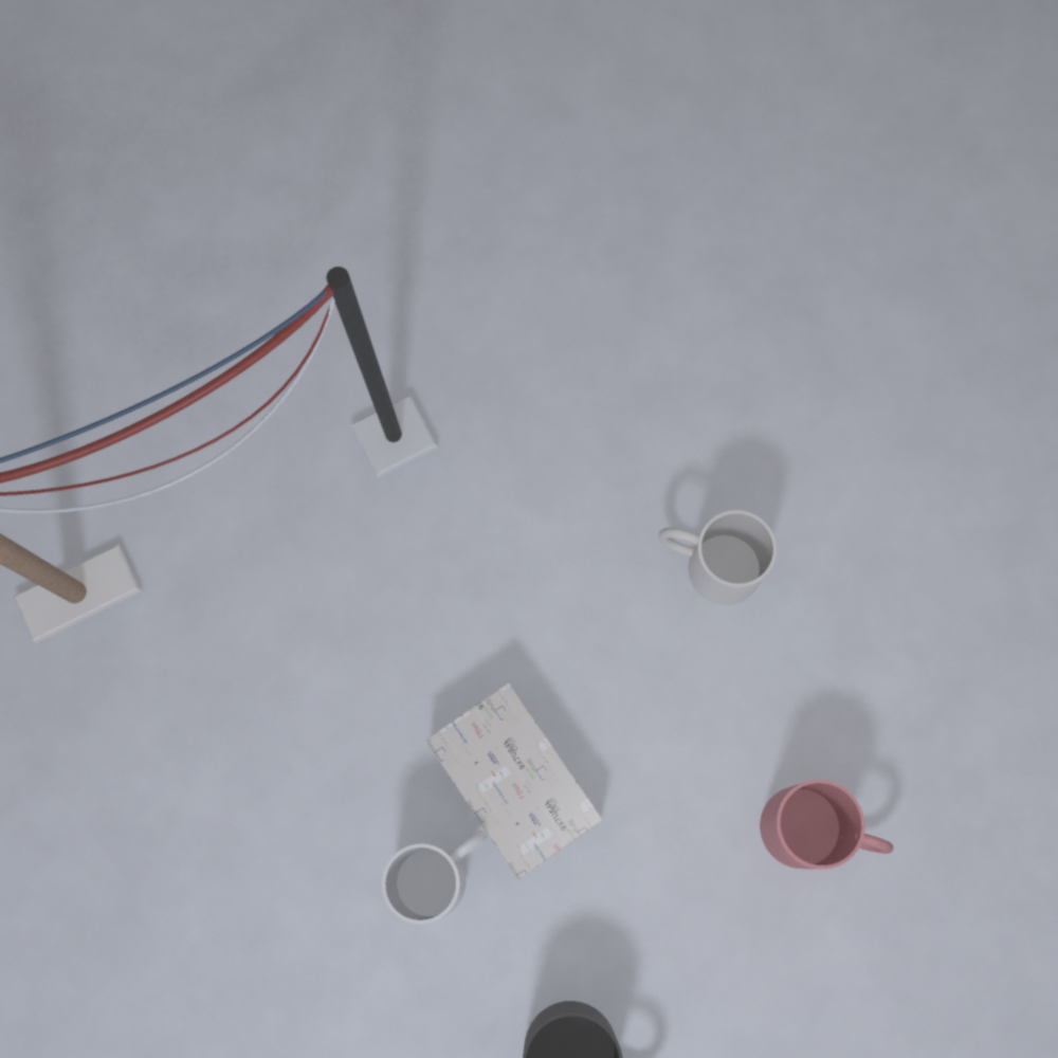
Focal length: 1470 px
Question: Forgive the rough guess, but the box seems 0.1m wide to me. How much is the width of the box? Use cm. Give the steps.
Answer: Distance from the camera ~ 134.6 cm
Edge pixels: (471, 809), (556, 751)
Size in pixels = sqrt((556 - 471)**2 + (809 - 751)**2) = 103 px
Real size = distance from the camera * size in pixels / focal length = 134.6 * 103 / 1470 = 9.4 cm
